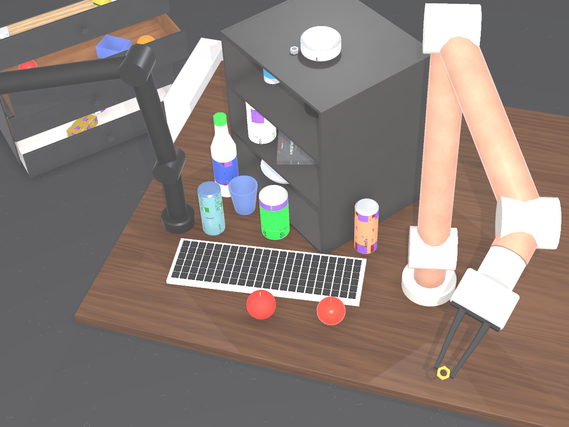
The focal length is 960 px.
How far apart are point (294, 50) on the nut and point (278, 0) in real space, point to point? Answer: 8.8 ft
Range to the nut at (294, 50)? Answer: 6.6 ft
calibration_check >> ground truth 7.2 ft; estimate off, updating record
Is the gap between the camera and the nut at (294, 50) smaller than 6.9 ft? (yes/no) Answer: no
